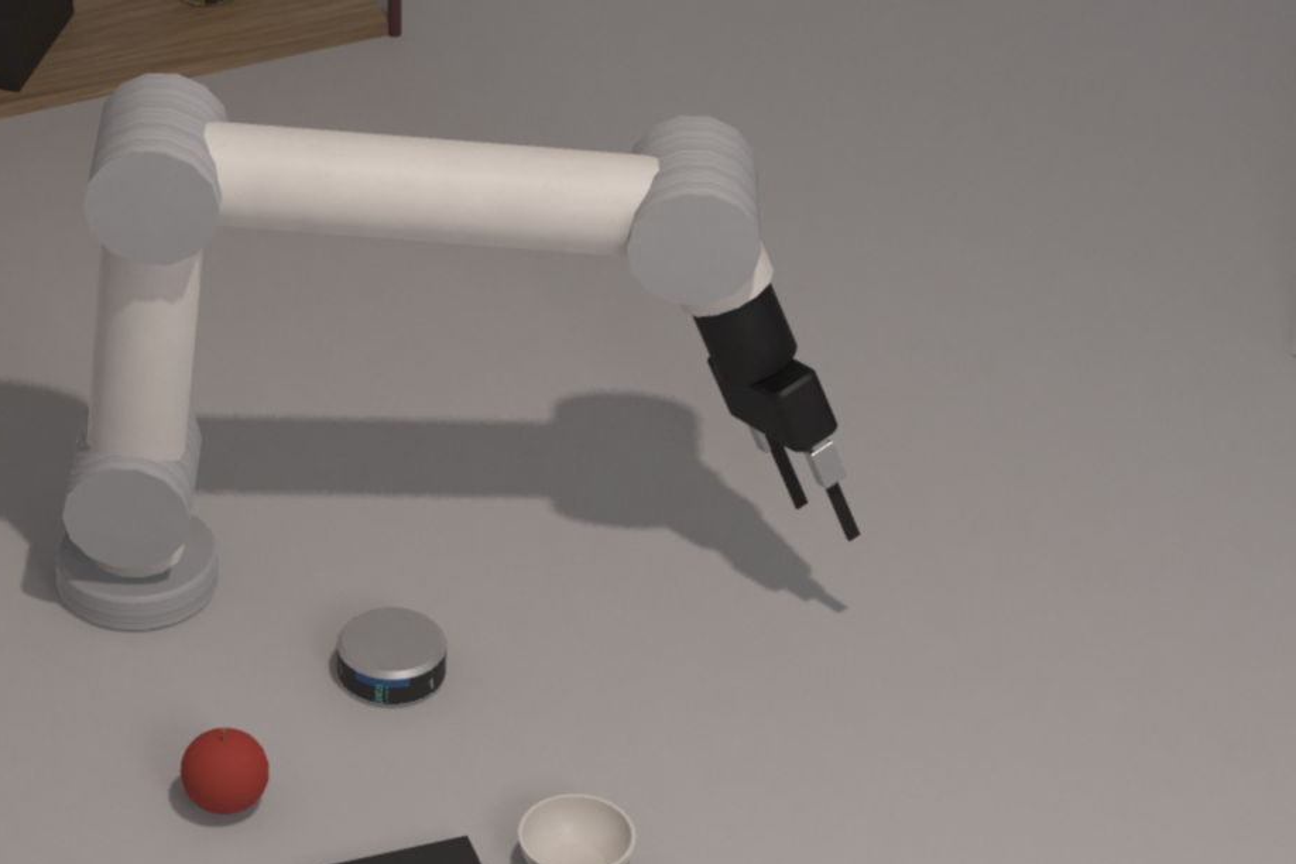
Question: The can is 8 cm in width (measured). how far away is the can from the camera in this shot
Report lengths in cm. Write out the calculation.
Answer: Physical span = 8.0 cm, as given
Opposite edges: (338, 656), (445, 656)
Span in pixels = 445 - 338 = 107 px
Focal length ~ 3610 px
Distance = focal length * physical span / span in pixels = 3610 * 8.0 / 107 = 269.9 cm
